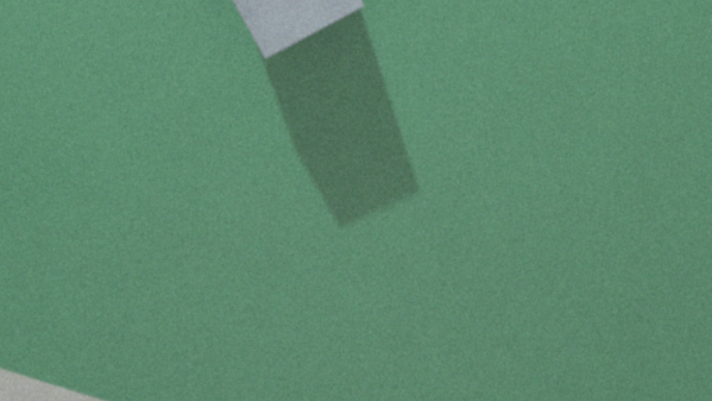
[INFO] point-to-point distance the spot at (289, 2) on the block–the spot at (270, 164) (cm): 11.6
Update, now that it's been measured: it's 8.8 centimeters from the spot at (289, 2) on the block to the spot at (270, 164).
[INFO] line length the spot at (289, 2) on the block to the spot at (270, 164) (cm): 8.8
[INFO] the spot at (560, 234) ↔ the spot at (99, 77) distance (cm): 23.4
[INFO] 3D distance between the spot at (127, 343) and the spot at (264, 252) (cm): 9.5
